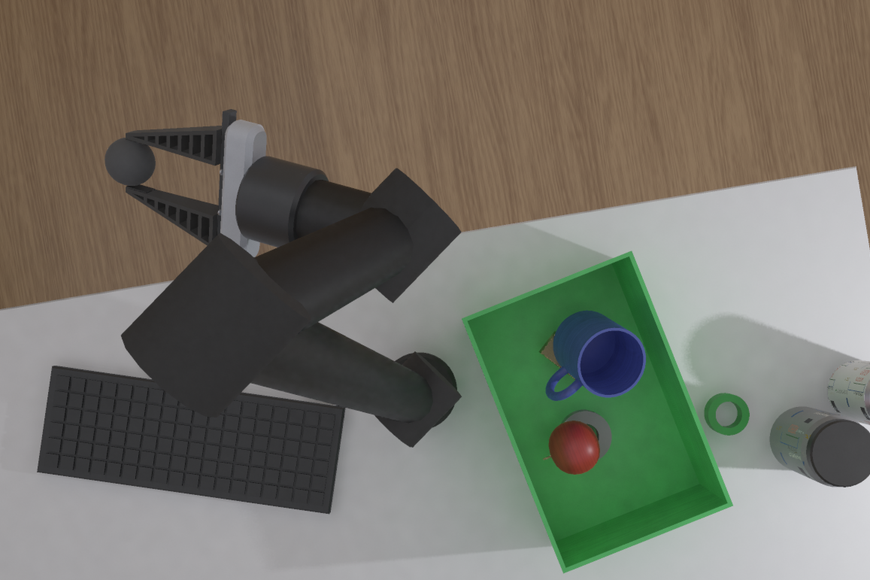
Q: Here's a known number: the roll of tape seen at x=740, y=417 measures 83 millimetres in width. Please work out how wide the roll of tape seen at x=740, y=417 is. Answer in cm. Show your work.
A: Physical size = 8.3 cm, as given
So the width is 8.3 cm.
